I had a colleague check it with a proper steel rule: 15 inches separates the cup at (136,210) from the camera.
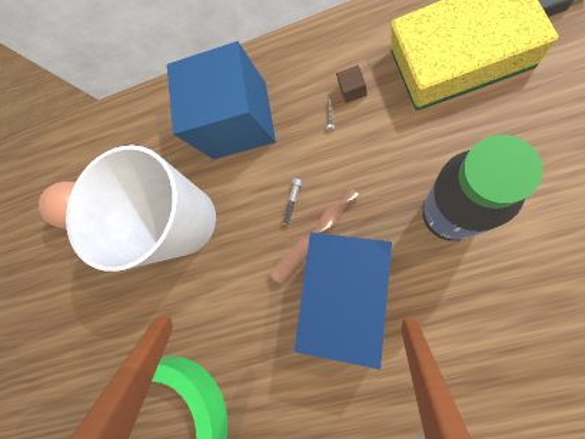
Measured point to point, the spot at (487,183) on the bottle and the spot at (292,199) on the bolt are 8.2 inches apart.
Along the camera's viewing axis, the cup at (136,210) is 15 inches out.
